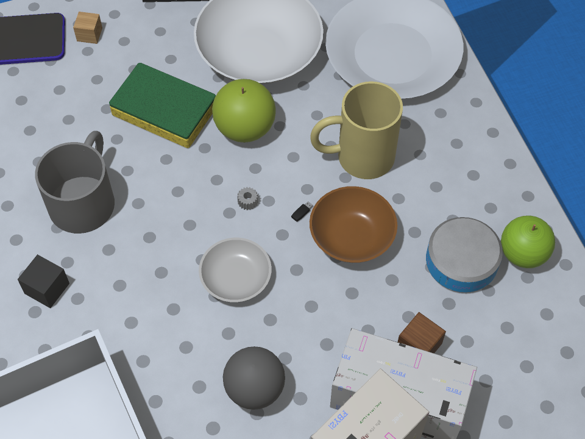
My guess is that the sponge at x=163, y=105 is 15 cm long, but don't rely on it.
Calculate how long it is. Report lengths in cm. 11.9 cm
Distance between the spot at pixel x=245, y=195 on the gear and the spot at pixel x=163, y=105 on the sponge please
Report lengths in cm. 16.1 cm
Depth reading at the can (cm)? 119.4 cm
